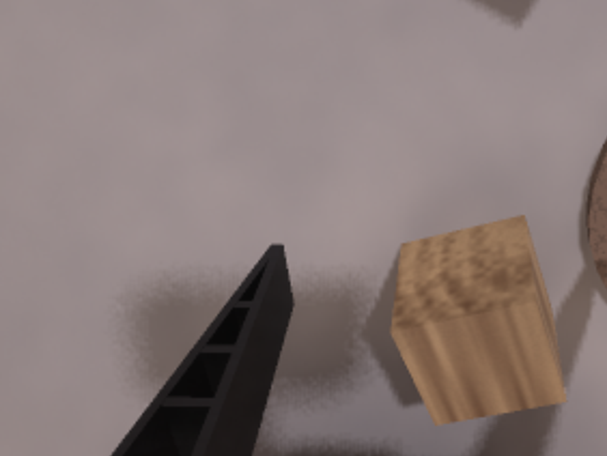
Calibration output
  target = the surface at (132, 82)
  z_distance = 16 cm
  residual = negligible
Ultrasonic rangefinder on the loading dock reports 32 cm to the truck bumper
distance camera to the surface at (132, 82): 16 cm
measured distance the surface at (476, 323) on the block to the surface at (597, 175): 4.4 cm
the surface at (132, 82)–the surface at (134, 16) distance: 1.5 cm
